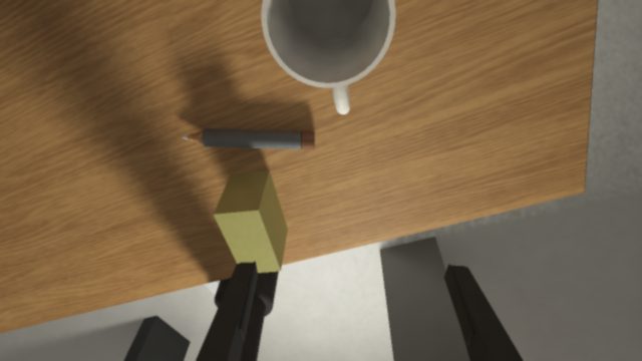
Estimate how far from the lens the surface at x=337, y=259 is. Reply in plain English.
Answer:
About 72 inches.
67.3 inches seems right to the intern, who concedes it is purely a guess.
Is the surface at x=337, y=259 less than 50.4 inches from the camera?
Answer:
Nope.
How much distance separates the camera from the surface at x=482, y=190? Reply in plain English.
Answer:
The depth is 15 inches.
